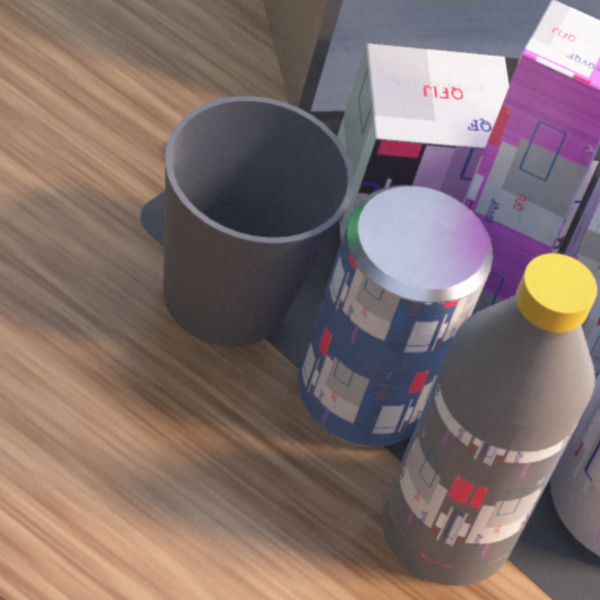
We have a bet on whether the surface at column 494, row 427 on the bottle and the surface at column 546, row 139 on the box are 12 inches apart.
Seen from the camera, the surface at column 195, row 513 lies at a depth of 40 inches.
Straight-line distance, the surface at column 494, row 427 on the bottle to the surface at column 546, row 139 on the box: 5 inches.
